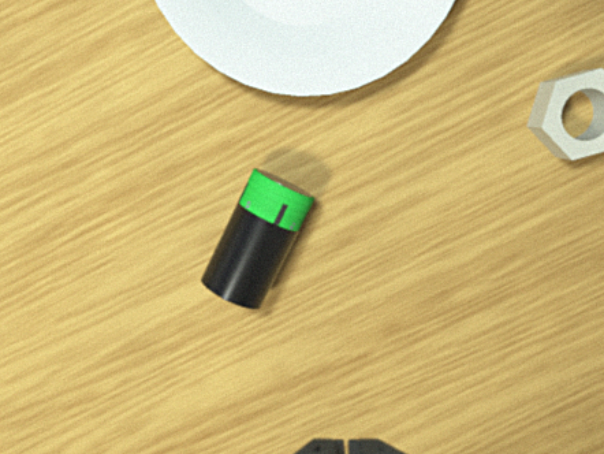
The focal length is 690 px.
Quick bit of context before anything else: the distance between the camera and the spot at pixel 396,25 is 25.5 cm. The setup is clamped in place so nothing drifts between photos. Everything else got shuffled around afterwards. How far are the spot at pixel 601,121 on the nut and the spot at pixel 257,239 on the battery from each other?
about 14 cm

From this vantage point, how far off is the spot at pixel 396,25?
25.5 cm

